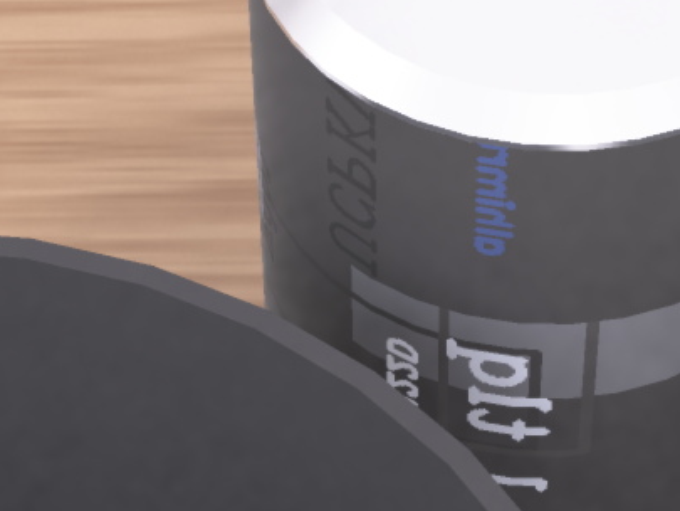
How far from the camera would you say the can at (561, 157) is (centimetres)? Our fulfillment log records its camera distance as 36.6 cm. 36.6
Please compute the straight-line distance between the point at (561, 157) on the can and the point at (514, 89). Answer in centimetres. 0.9
